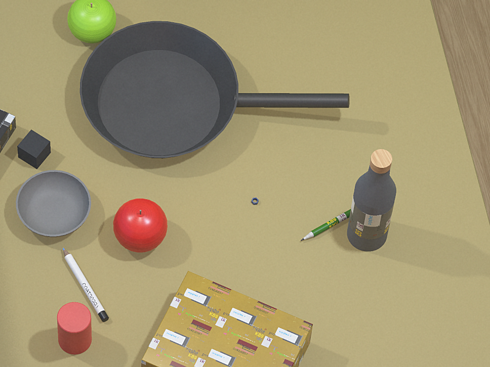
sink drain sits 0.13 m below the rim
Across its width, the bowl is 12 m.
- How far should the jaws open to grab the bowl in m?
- It looks closer to 0.11 m, so I'd double-check that 12 m.
